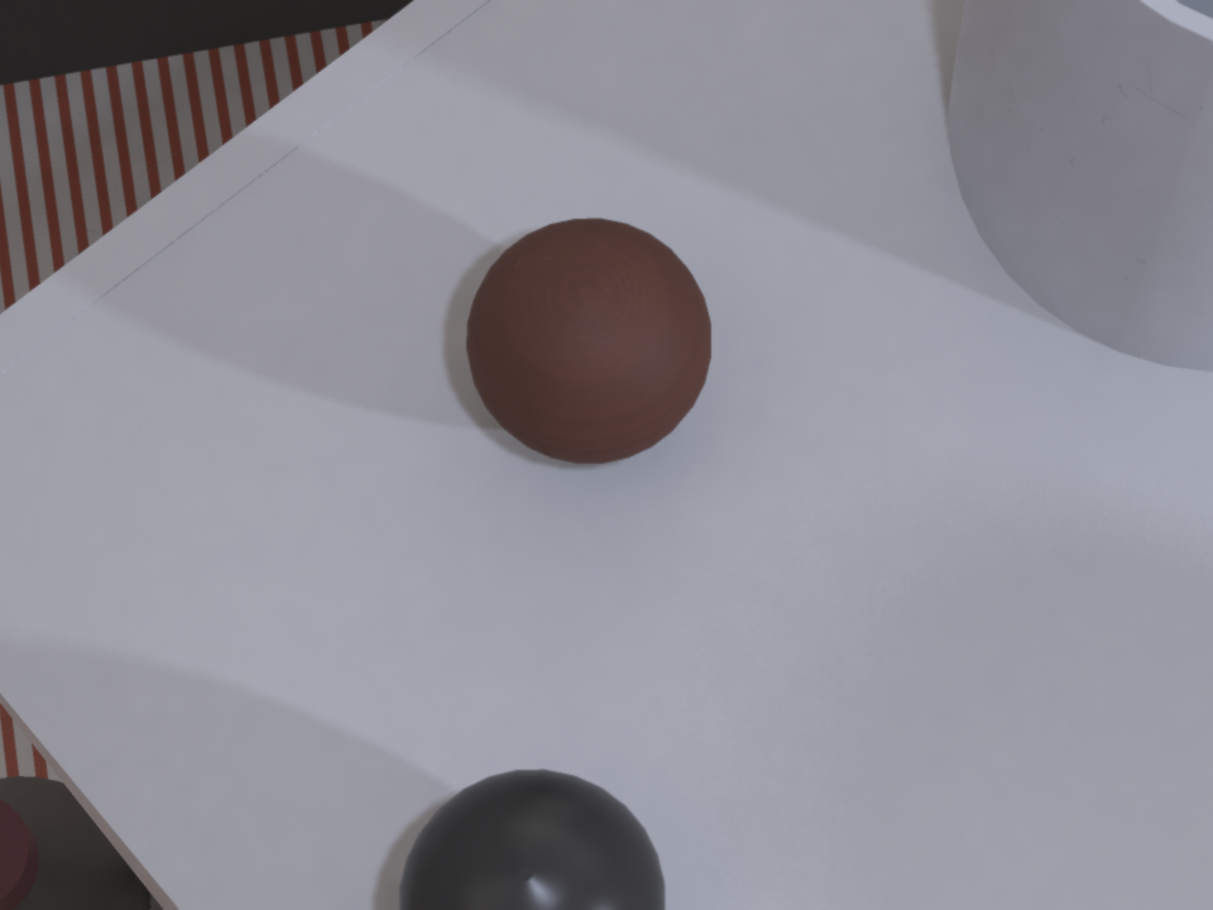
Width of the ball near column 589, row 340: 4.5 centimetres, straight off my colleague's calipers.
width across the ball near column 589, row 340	4.5 centimetres
